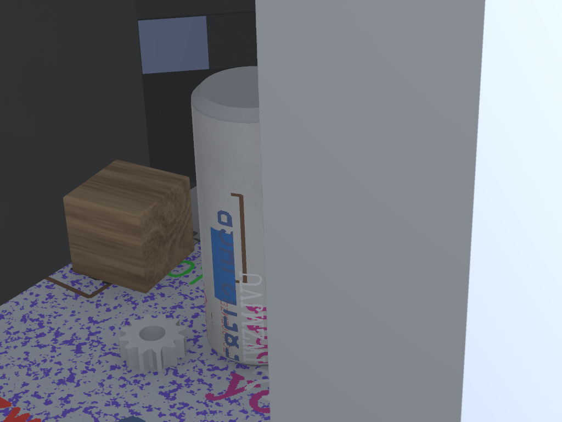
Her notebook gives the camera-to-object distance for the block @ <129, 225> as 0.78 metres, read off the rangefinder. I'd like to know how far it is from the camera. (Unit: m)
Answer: 0.78 metres
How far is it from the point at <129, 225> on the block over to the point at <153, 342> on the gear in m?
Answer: 0.09 metres
